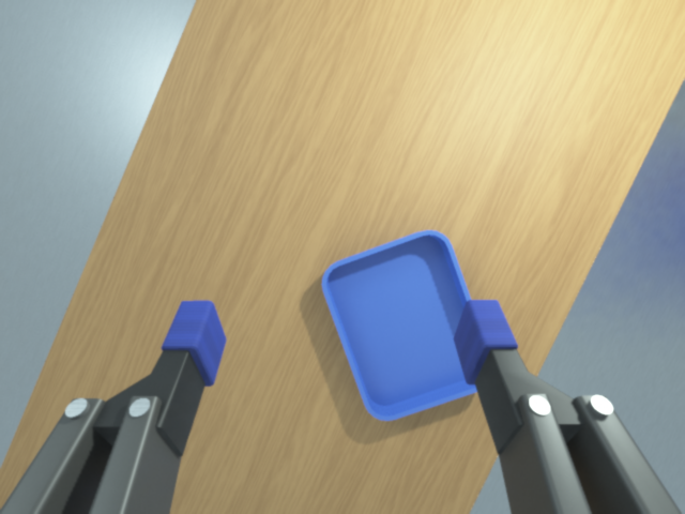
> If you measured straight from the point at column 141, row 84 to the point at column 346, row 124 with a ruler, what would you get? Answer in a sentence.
The direct distance between the point at column 141, row 84 and the point at column 346, row 124 works out to 105.6 cm.
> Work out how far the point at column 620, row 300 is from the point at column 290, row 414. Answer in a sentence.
Going straight from the point at column 620, row 300 to the point at column 290, row 414 covers 117 cm.
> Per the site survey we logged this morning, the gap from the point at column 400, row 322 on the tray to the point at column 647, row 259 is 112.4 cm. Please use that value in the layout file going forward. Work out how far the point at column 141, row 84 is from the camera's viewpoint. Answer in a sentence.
The distance from the camera to the point at column 141, row 84 is 116 cm.
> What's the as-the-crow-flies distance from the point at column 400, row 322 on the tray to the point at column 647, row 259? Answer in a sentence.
The direct distance between the point at column 400, row 322 on the tray and the point at column 647, row 259 works out to 112.4 cm.
